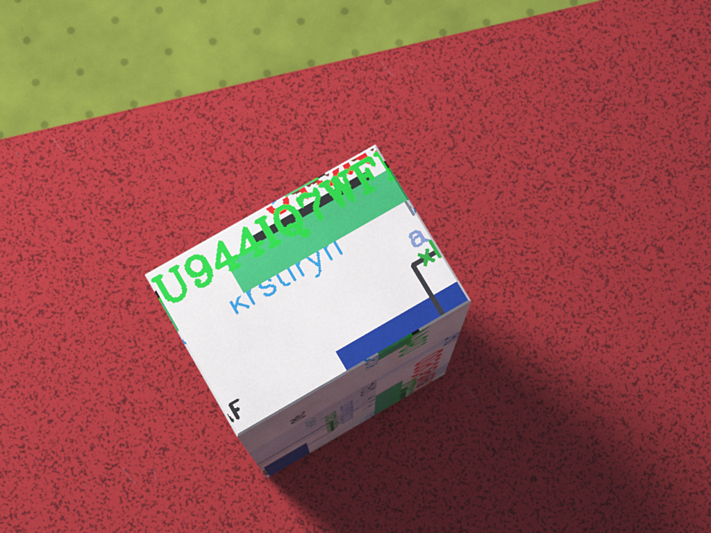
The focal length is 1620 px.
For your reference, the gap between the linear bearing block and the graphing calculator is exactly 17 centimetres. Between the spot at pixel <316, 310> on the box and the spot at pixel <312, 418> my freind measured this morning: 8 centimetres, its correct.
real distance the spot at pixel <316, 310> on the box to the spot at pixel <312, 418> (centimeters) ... 8
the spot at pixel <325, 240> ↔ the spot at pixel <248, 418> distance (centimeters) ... 7
